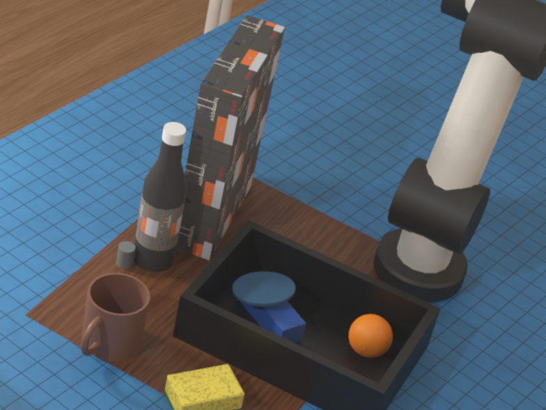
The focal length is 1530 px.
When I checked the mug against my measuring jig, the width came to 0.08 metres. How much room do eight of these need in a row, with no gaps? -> 0.64 metres
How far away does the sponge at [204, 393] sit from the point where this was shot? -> 1.96 metres
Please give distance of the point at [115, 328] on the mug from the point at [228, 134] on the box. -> 0.31 metres
